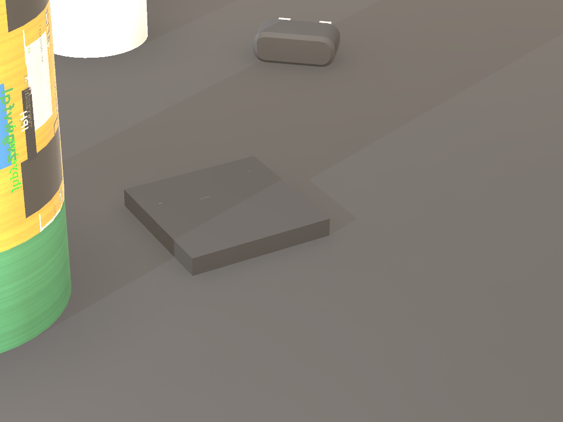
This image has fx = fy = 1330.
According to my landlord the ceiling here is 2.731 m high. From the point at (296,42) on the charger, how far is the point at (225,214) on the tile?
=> 0.168 m
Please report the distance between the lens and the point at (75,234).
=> 0.535 m
